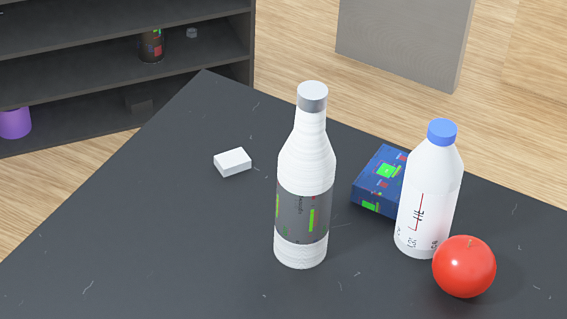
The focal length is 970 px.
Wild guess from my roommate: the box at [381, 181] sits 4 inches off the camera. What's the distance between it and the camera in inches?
Close to 45 inches.
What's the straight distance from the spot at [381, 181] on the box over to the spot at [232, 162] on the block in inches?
It's about 7 inches.
